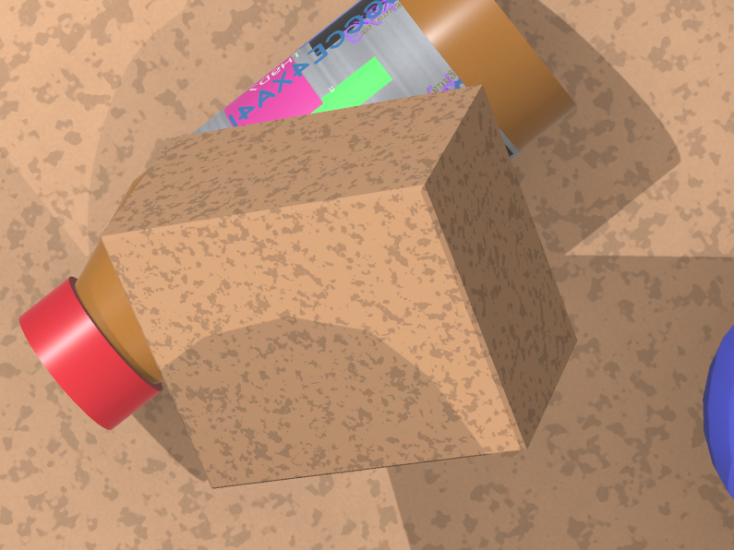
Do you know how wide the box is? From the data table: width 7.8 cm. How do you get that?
Real span = 7.8 cm, as given
No estimate is needed, so the answer is 7.8 cm.
